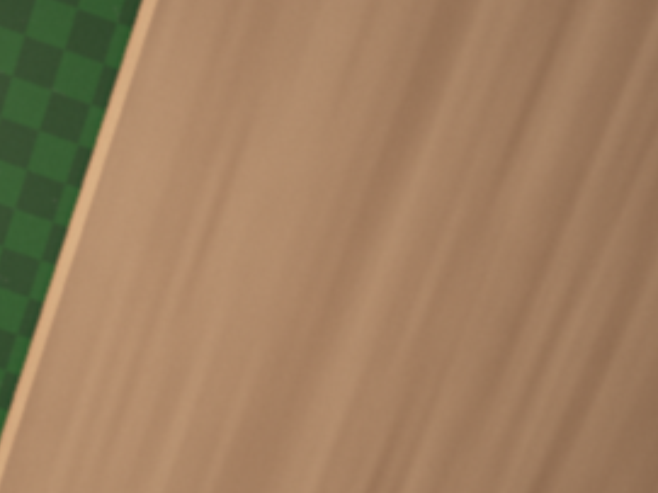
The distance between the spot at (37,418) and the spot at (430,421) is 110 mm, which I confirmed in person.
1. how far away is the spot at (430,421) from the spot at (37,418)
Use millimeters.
110
